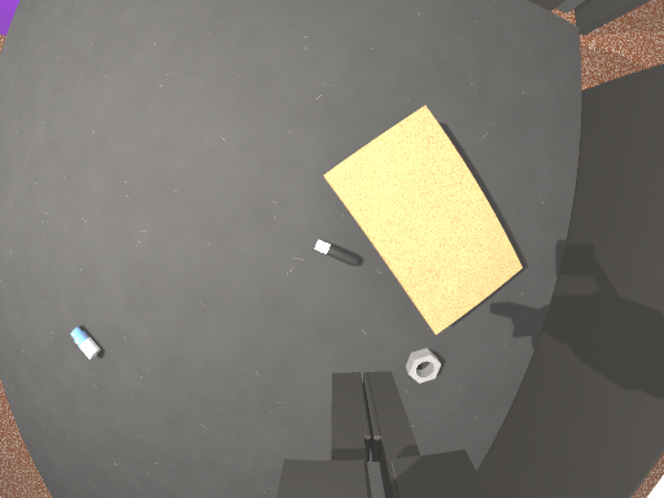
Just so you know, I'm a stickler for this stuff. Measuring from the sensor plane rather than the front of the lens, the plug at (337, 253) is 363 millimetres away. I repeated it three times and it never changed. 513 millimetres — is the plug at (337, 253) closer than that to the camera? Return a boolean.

True

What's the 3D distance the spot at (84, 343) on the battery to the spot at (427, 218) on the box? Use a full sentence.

Taking depth into account, the spot at (84, 343) on the battery and the spot at (427, 218) on the box are 507 millimetres apart.

